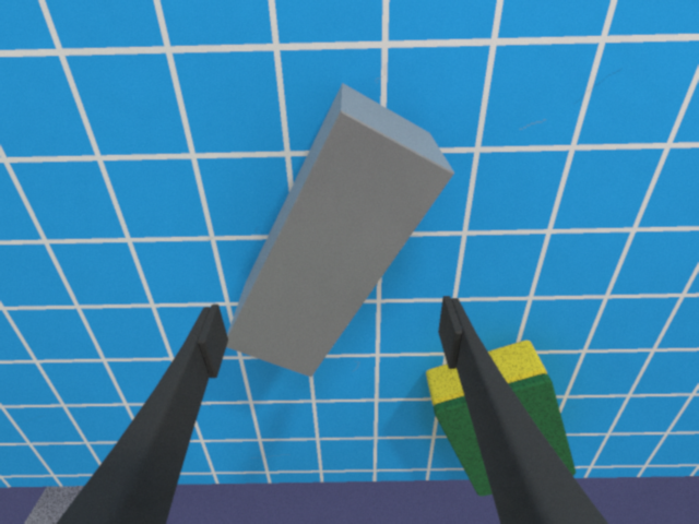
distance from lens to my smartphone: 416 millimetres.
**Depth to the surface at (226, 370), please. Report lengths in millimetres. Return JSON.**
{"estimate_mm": 243}

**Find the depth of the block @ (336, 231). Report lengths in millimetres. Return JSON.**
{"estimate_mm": 139}

